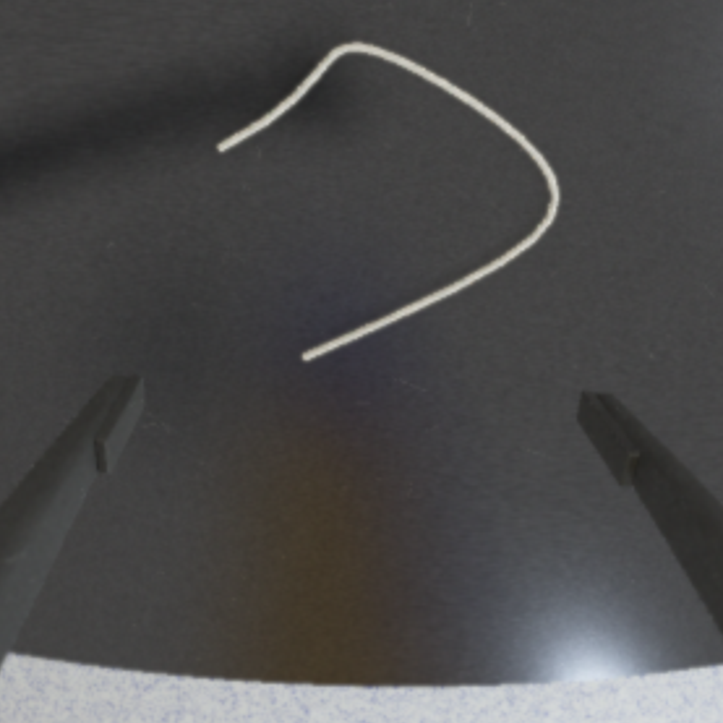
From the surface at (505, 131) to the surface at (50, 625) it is 50 centimetres.
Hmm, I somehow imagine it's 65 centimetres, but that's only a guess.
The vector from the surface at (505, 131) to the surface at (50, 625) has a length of 50 centimetres.
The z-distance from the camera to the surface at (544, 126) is 40 centimetres.
